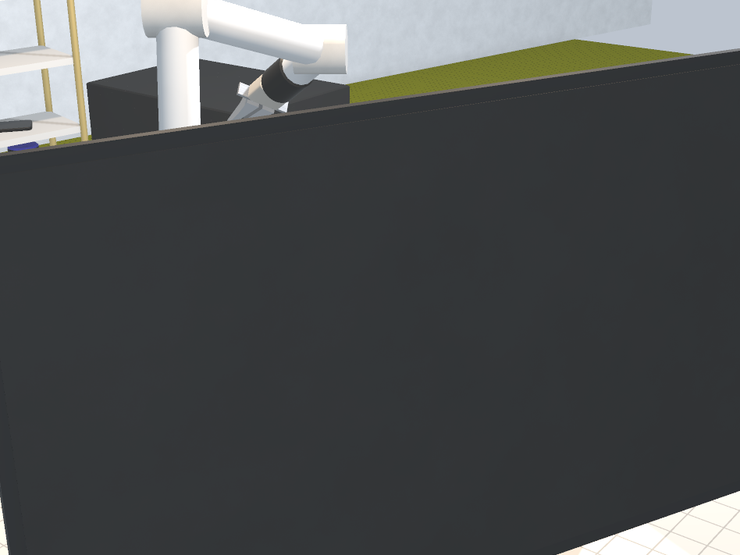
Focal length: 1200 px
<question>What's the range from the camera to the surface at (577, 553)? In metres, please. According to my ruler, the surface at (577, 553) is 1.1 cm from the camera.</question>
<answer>I think there's been a mix-up: it looks like 1.08 m, not 1.1 cm.</answer>
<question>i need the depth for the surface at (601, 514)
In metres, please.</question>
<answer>about 0.9 m</answer>
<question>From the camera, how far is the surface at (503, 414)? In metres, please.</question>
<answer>about 0.82 m</answer>
